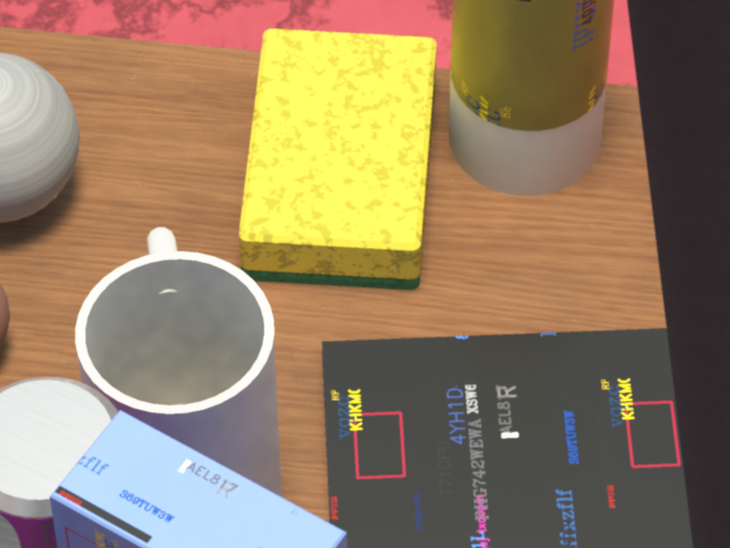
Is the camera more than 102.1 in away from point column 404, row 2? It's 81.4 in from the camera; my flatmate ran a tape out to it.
No.
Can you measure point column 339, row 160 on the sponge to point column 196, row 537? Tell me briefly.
It comes to 11.5 in.
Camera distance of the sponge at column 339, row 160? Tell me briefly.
The depth is 46.3 in.
